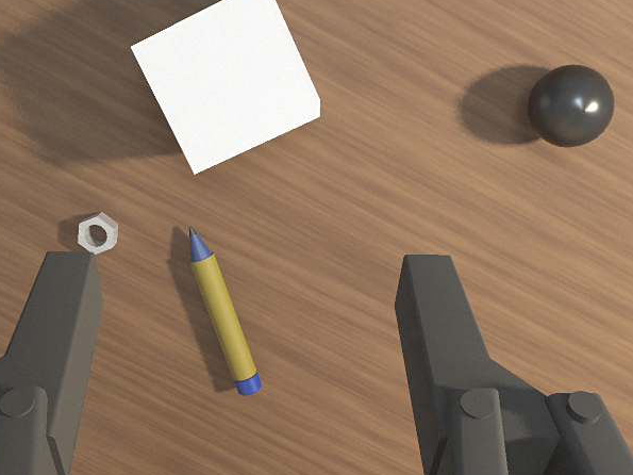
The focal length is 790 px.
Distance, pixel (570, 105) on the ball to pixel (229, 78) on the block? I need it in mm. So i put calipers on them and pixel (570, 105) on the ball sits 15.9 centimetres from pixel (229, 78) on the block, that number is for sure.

Straight line: 159 millimetres.

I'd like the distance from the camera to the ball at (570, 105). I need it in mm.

The camera is 373 millimetres from the ball at (570, 105).

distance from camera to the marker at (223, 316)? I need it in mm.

Depth: 432 millimetres.

